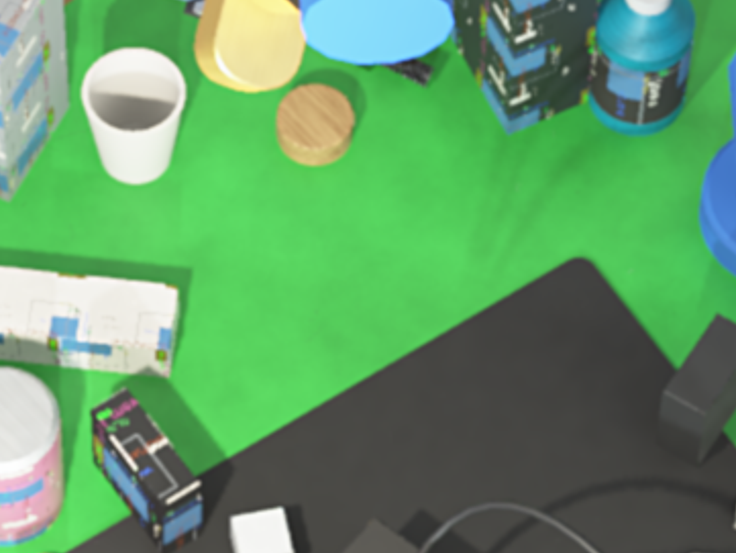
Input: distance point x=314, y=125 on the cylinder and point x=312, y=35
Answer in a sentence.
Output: Going straight from point x=314, y=125 on the cylinder to point x=312, y=35 covers 0.52 m.
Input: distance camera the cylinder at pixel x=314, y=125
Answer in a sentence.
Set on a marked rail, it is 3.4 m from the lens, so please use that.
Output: The range from the camera to the cylinder at pixel x=314, y=125 is 3.4 m.
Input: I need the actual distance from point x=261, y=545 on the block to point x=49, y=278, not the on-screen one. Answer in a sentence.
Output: Between point x=261, y=545 on the block and point x=49, y=278, the distance is 0.23 m.
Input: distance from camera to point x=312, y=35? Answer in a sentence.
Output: The camera sees point x=312, y=35 at a depth of 2.89 m.
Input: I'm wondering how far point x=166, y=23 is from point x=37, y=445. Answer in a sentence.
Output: A string stretched from point x=37, y=445 to point x=166, y=23 would measure 0.39 m.
